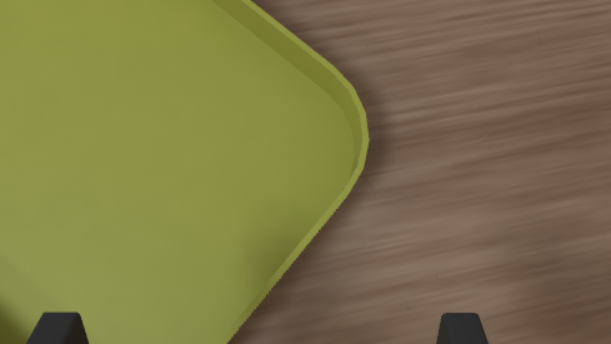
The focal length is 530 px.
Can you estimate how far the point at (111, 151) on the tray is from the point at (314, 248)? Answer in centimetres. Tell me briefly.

The distance is about 8.9 centimetres.

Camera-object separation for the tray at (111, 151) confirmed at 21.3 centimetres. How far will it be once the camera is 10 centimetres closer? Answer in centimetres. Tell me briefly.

That would be 11.3 centimetres.

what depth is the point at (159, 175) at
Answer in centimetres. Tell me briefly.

The depth is 21.2 centimetres.

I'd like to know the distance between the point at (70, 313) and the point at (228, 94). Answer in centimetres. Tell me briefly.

It comes to 12.3 centimetres.

